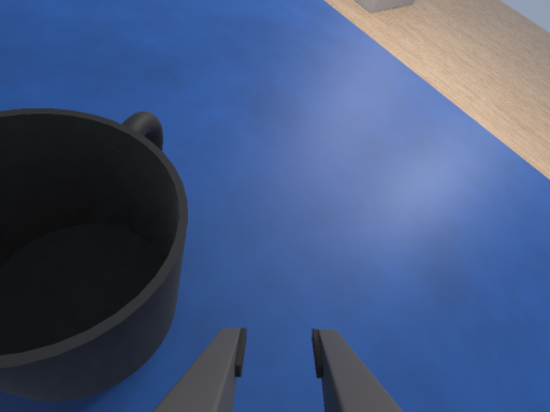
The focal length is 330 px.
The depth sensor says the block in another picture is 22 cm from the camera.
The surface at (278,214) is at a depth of 23 cm.
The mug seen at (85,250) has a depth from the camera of 18 cm.
